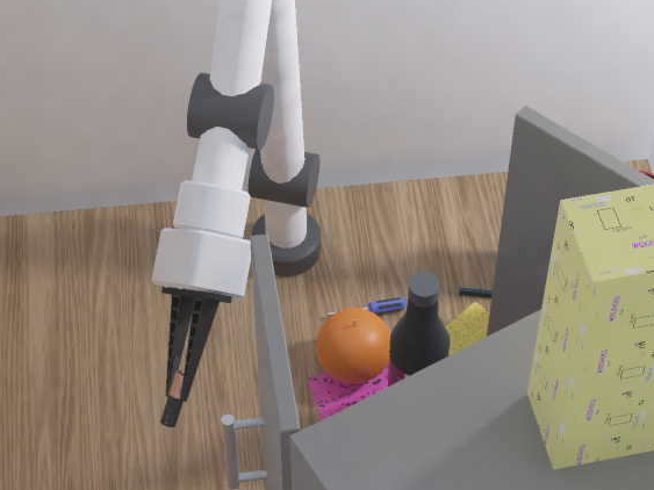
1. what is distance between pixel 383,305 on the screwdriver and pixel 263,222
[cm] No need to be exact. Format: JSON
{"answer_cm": 17}
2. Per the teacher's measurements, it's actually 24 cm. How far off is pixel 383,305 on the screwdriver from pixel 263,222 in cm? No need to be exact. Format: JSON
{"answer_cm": 24}
